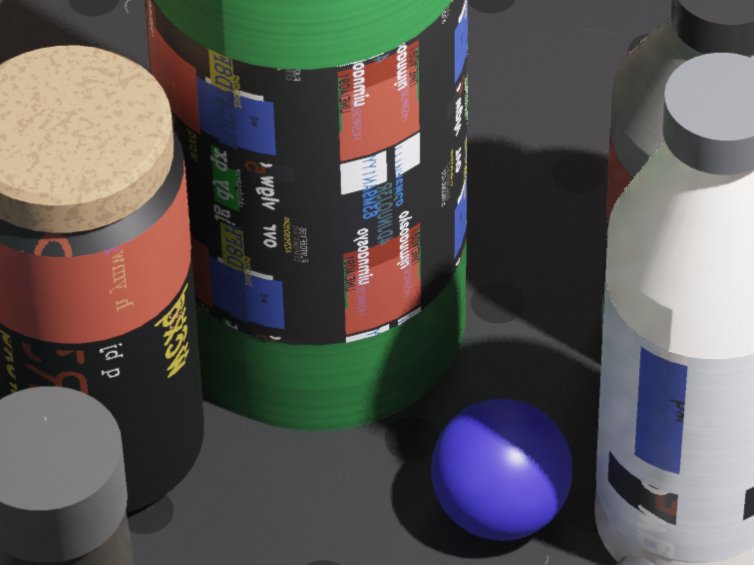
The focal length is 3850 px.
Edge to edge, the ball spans 3.9 cm.
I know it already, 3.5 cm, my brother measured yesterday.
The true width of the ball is 3.5 cm.
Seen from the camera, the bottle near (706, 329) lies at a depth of 89.1 cm.
